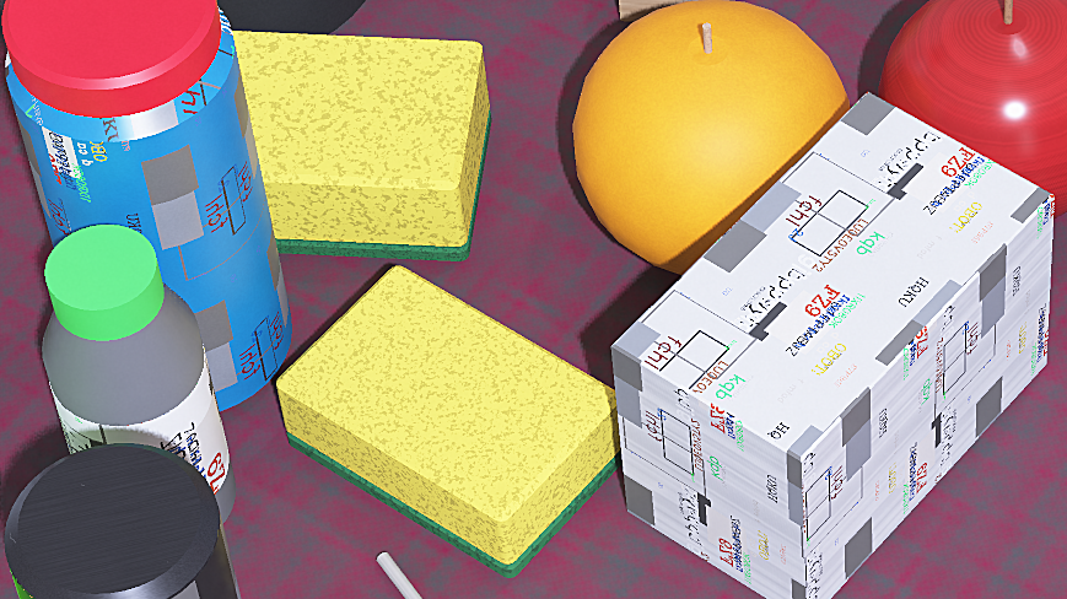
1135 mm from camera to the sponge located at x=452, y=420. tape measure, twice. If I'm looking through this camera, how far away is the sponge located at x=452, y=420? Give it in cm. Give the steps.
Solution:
Distance ≈ 113.5 cm (given)
No estimate is needed, so the answer is 113.5 cm.
